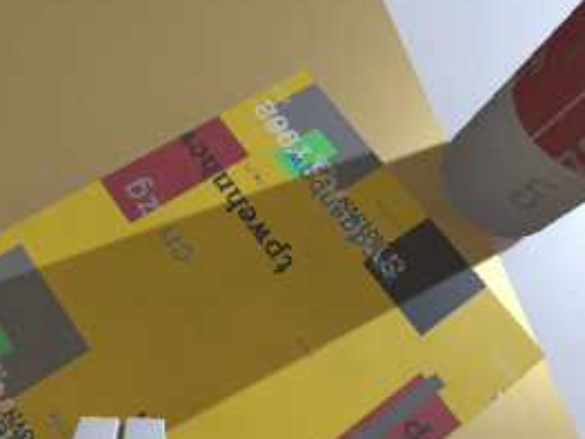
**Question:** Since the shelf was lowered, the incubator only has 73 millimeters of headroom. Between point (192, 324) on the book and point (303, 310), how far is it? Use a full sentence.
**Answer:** Between point (192, 324) on the book and point (303, 310), the distance is 40 millimeters.

